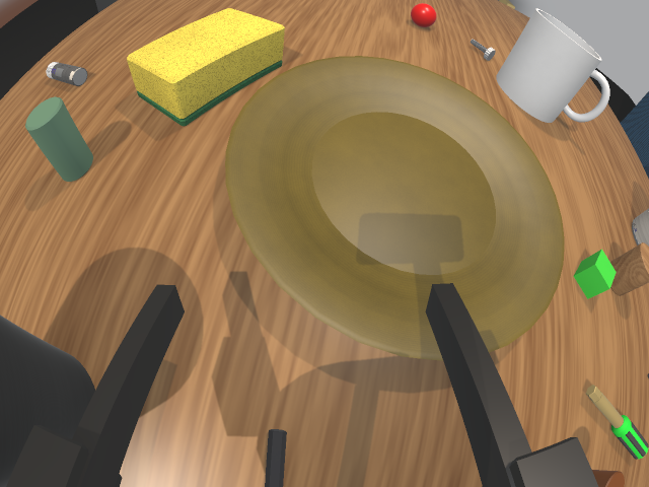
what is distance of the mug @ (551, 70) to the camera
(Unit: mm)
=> 220 millimeters
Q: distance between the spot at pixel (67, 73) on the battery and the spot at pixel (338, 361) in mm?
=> 329 millimeters
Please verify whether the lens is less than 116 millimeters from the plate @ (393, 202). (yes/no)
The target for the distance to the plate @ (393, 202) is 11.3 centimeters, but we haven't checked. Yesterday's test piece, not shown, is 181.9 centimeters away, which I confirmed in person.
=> no
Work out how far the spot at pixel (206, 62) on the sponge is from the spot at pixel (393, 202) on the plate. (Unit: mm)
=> 150 millimeters
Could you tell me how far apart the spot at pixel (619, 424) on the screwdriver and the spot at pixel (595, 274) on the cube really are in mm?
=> 119 millimeters
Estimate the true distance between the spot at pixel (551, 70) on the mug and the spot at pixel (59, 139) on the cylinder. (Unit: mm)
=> 416 millimeters
